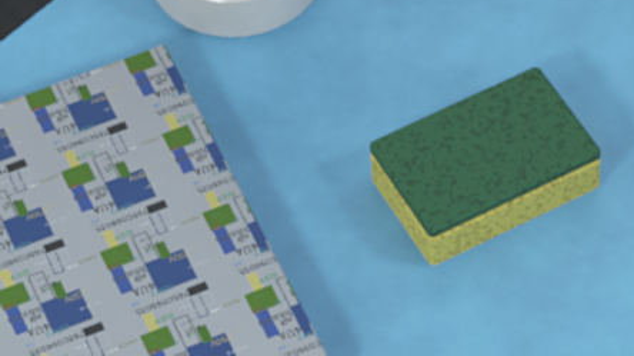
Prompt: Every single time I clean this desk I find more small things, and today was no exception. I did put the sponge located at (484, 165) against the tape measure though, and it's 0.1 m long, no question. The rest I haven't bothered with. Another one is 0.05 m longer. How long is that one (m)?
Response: 0.15 m

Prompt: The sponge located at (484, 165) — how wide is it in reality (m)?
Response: Approx. 0.07 m

